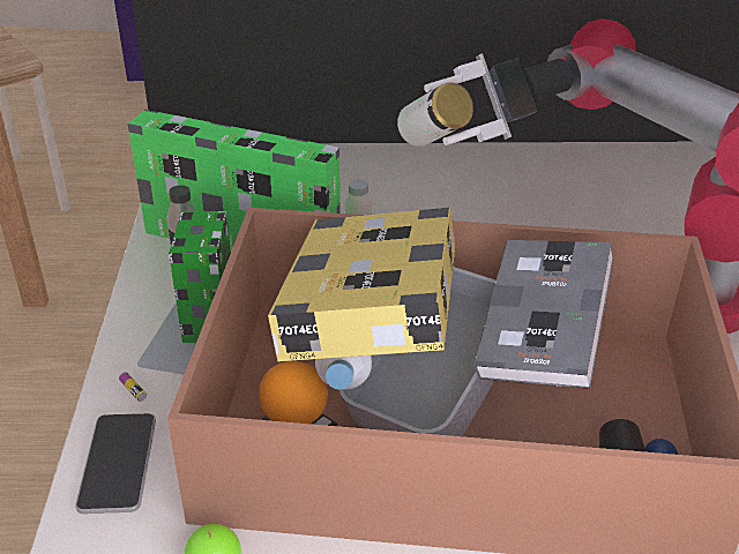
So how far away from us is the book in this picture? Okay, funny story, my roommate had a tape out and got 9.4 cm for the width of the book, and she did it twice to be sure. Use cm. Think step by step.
Physical span = 9.4 cm (from the question)
Edge pixels: (491, 301), (601, 320)
Span in the image = sqrt((601 - 491)^2 + (320 - 301)^2) = 112 px
Focal length: about 940 px
Distance = focal length * physical span / span in the image = 940 * 9.4 / 112 = 78.9 cm
